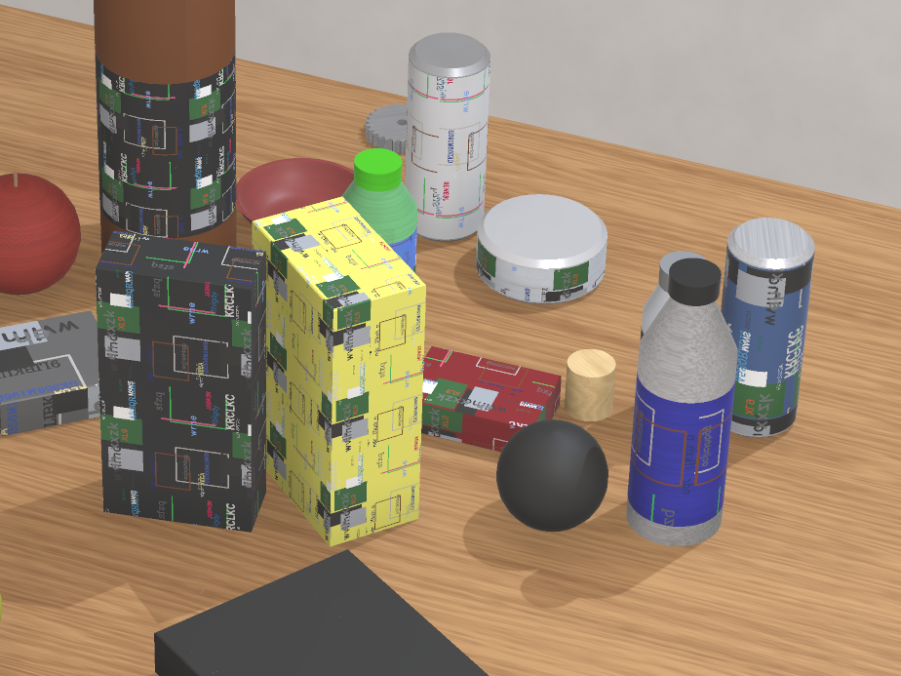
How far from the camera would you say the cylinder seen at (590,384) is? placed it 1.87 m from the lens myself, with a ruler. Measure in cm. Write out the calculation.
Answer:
Distance ≈ 187.0 cm (as stated)
So the depth is 187.0 cm.
